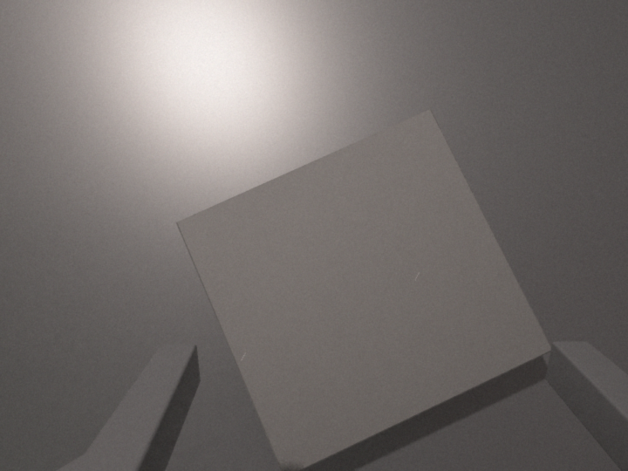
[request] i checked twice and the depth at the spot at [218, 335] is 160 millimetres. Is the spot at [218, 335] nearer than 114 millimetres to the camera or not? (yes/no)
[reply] No
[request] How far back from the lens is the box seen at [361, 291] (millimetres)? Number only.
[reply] 145
